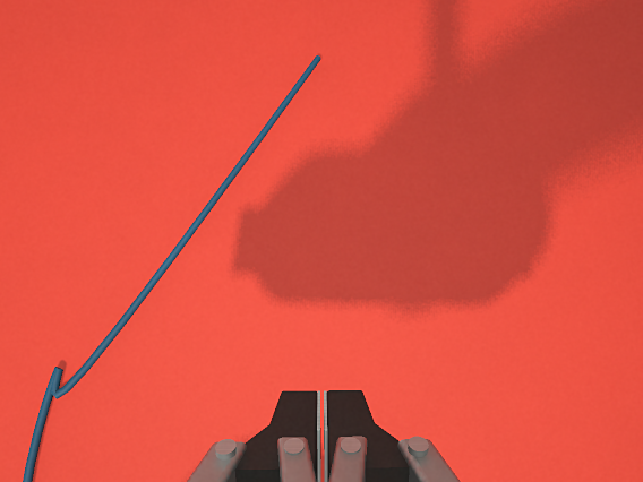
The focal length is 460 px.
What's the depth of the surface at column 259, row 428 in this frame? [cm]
~17.6 centimeters
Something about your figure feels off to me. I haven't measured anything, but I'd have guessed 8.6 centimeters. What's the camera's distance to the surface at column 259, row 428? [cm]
~17.6 centimeters
